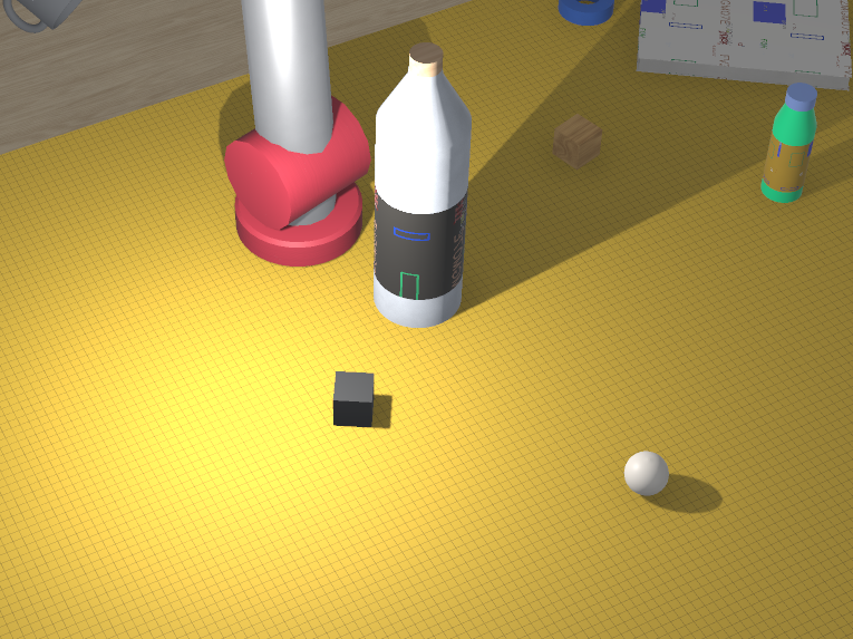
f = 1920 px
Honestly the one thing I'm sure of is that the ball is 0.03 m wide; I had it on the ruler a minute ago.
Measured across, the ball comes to 0.03 m.
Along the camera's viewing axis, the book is 1.71 m out.
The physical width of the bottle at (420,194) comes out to 0.07 m.
